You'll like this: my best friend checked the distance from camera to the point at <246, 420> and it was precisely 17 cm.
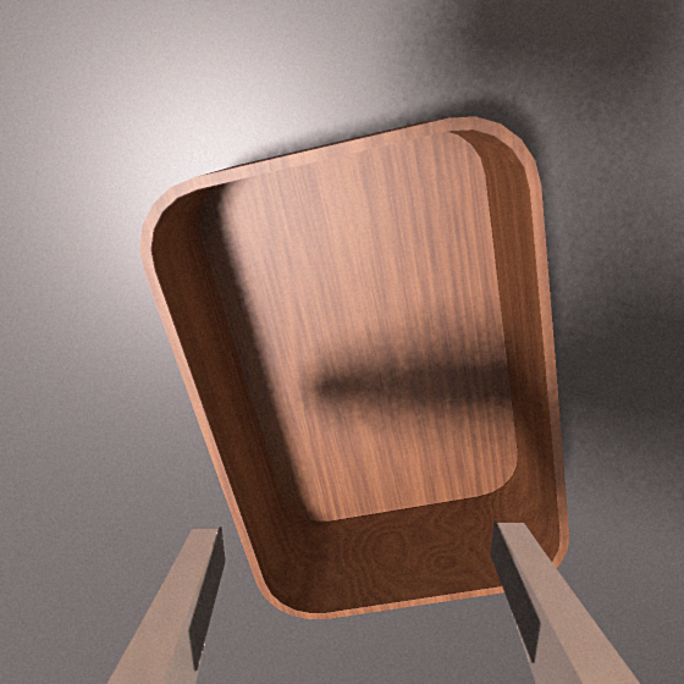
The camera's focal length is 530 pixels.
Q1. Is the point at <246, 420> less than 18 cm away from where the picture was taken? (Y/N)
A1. Y

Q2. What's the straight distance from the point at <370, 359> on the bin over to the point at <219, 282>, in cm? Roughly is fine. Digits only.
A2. 5

